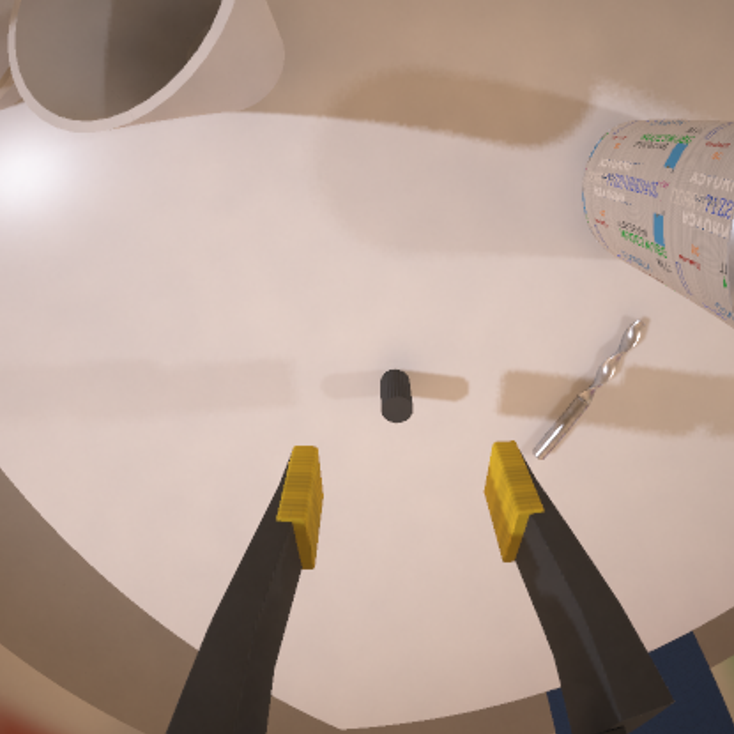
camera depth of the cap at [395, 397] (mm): 204
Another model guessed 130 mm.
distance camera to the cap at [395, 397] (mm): 204
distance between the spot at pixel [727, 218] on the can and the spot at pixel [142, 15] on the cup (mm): 204
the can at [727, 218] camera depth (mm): 87
